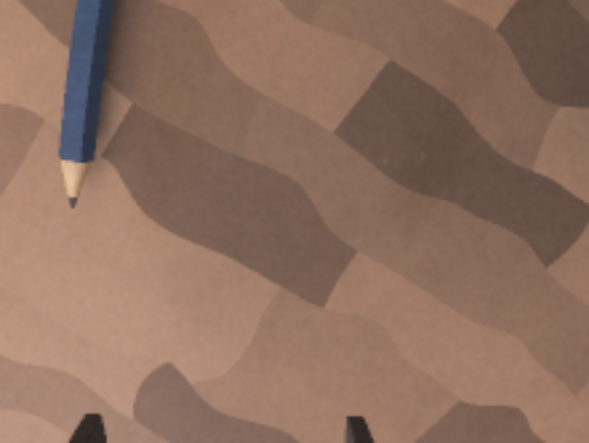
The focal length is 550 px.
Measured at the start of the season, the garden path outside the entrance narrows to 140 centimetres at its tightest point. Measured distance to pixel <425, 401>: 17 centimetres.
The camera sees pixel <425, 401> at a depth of 17 centimetres.
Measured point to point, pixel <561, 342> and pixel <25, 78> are 18.2 centimetres apart.
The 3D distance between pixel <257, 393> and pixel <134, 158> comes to 7.9 centimetres.
